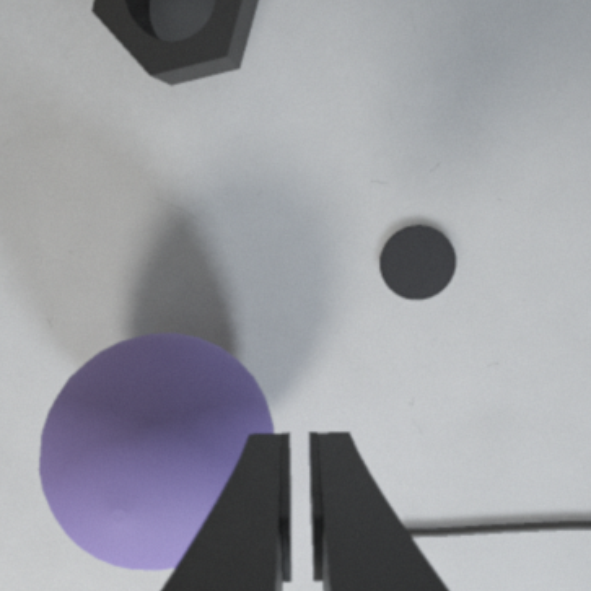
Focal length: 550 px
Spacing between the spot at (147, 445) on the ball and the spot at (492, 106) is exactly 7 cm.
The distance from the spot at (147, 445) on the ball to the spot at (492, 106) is 7 cm.
